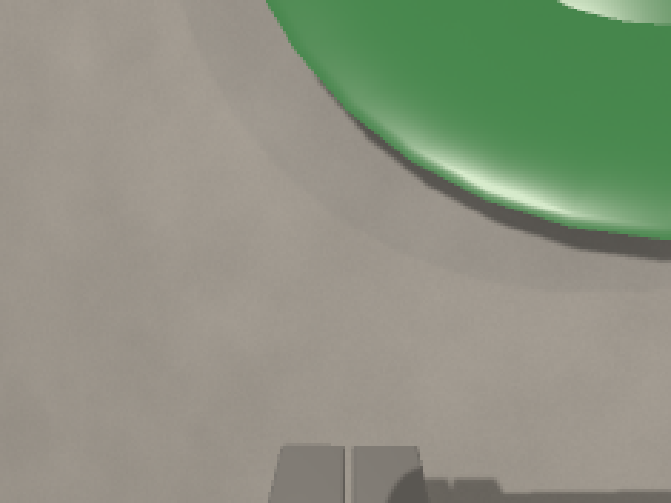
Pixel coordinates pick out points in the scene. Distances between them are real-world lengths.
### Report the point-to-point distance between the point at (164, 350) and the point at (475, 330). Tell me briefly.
Somewhere around 7.8 cm.

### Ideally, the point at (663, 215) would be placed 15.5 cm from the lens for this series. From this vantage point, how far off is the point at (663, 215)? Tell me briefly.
Roughly 15.9 cm.

